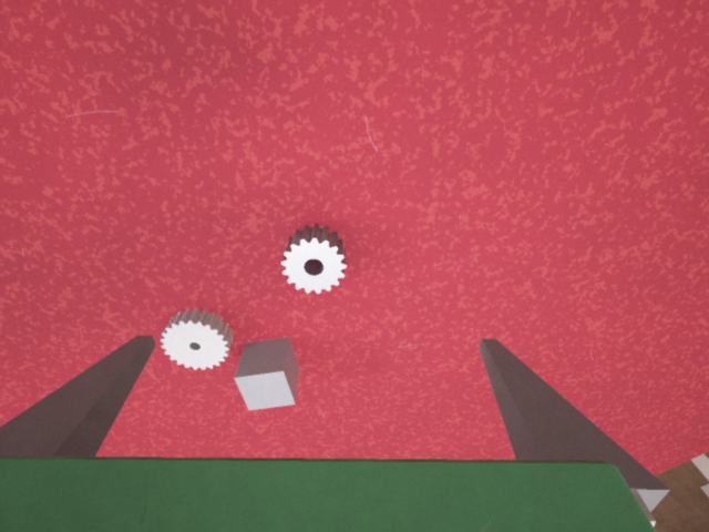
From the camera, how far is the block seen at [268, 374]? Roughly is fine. 21 centimeters
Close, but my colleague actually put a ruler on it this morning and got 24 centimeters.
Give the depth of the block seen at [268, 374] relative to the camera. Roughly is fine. 24 centimeters
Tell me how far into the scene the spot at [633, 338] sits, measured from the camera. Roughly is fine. 28 centimeters
